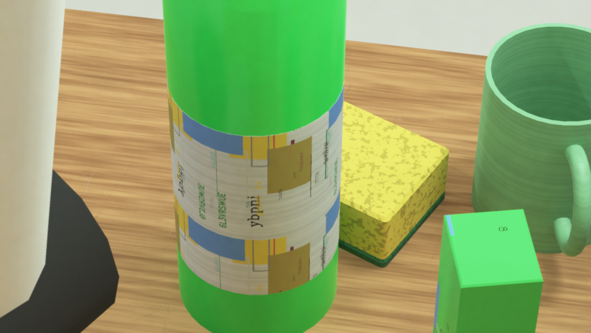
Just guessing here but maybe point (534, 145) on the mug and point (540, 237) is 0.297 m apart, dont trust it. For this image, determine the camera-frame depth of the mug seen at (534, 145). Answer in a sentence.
The camera sees the mug seen at (534, 145) at a depth of 0.947 m.
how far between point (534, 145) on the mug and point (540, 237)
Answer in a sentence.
The direct distance between point (534, 145) on the mug and point (540, 237) works out to 0.07 m.
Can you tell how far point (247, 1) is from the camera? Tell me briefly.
The distance between the lens and point (247, 1) is 0.789 m.
